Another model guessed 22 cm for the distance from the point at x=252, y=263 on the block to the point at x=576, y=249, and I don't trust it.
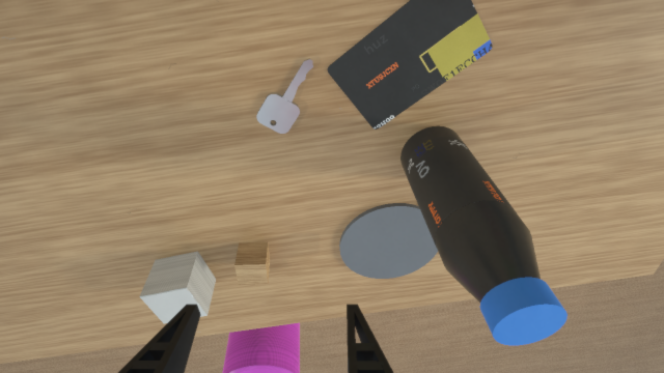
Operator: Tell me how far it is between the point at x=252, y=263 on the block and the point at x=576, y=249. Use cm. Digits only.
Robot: 29.6
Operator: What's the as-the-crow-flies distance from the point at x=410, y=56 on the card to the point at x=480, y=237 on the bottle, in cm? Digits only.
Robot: 11.4
